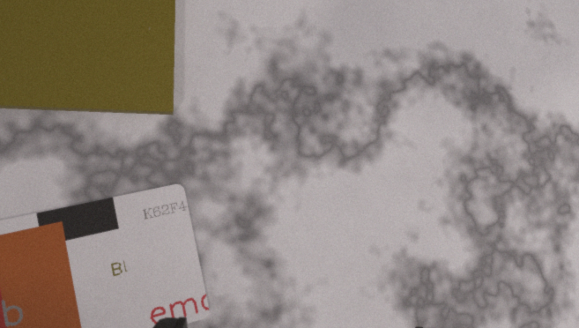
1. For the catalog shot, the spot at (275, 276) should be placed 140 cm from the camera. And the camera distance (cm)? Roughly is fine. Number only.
20
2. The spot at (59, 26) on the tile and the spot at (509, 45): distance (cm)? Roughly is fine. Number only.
21
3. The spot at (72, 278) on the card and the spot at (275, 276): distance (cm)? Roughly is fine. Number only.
8
